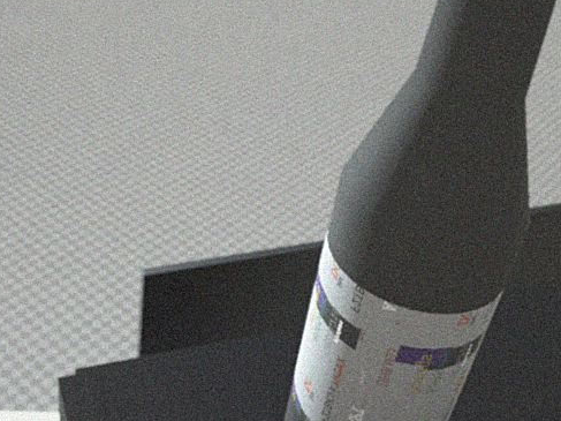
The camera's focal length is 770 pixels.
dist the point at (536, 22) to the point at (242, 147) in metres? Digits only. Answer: 2.747
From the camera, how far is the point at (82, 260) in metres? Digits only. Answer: 2.29
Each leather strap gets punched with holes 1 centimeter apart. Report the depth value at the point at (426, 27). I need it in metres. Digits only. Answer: 4.173
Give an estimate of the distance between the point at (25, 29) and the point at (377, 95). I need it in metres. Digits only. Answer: 1.642
